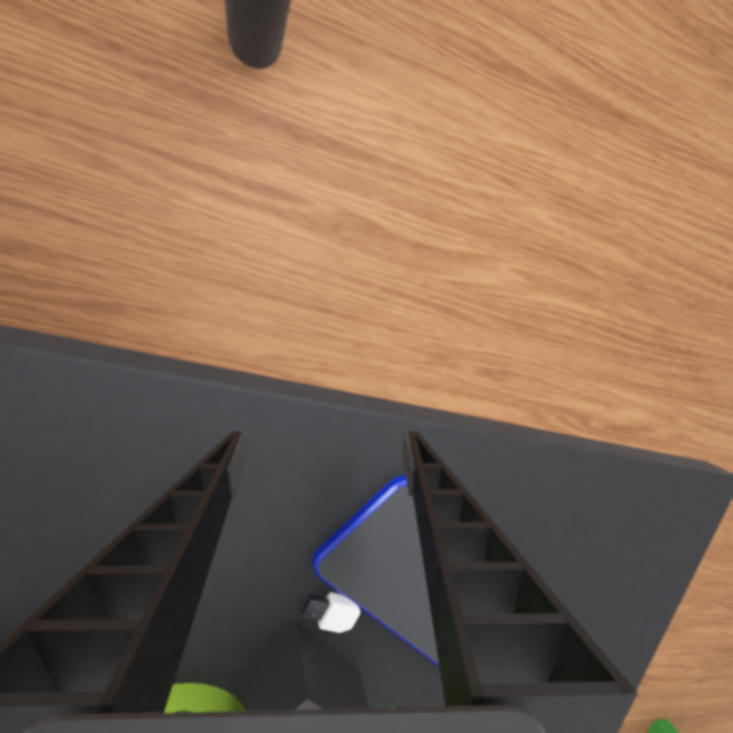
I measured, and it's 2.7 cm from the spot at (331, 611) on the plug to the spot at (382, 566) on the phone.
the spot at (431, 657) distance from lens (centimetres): 19.7
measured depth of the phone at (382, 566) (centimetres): 17.6
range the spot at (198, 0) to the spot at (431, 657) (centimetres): 67.8
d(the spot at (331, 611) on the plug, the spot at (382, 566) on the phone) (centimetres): 2.7
